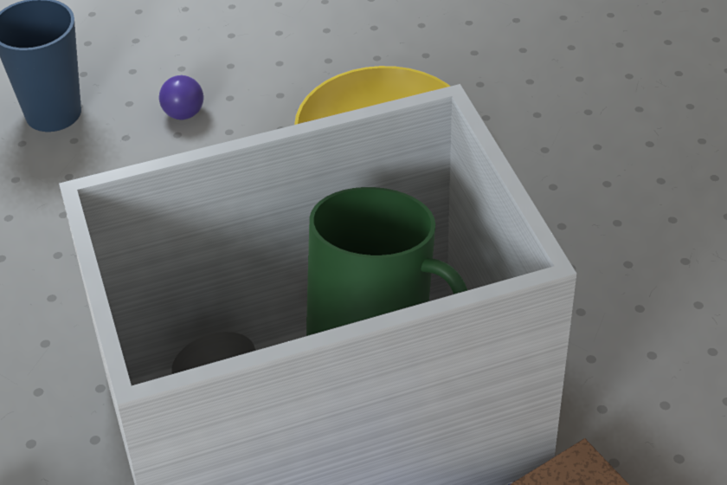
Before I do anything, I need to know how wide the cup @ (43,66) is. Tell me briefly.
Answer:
Somewhere near 0.067 meters.
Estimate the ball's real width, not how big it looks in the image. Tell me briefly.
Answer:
0.042 meters, roughly.
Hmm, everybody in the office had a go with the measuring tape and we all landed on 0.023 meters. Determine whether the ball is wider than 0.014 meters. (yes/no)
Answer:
yes
